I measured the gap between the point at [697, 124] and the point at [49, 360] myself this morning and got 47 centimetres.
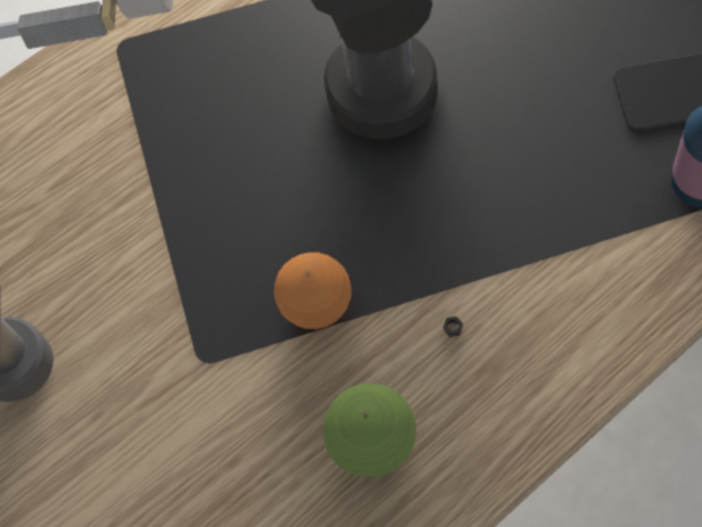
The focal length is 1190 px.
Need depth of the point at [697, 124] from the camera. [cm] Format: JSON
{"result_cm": 78.5}
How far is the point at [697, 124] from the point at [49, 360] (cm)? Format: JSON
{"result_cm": 47}
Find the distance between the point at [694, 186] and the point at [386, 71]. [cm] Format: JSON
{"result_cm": 23.3}
